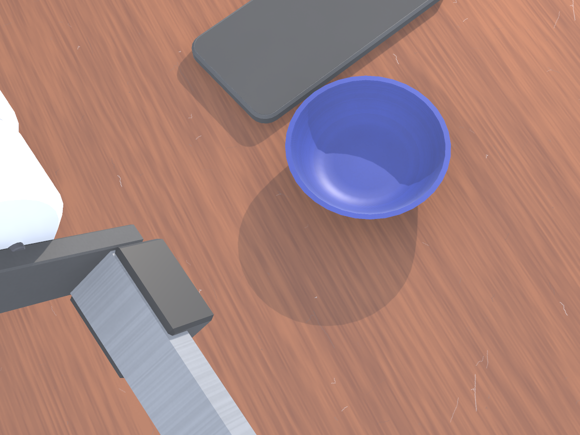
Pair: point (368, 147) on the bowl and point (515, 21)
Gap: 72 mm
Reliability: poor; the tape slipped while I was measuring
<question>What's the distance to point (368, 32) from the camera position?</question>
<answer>595 mm</answer>
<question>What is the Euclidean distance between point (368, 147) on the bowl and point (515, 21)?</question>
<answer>129 mm</answer>
